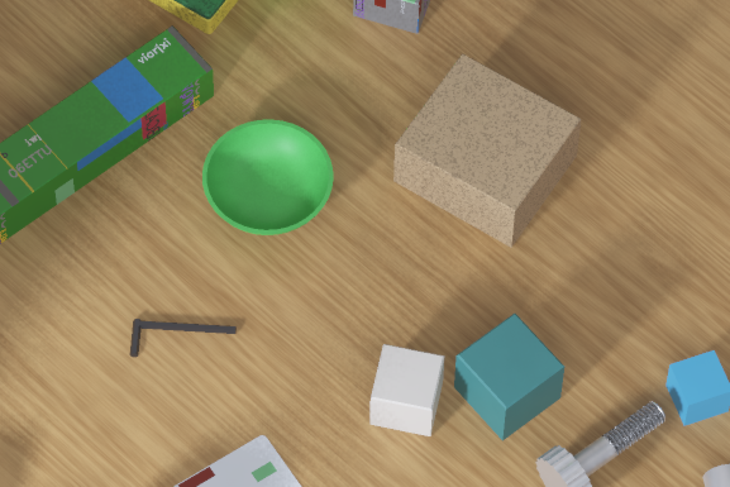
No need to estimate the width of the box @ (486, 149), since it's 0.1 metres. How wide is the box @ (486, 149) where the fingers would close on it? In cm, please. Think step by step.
Physical size = 10.0 cm (given)
Answer: 10.0 cm
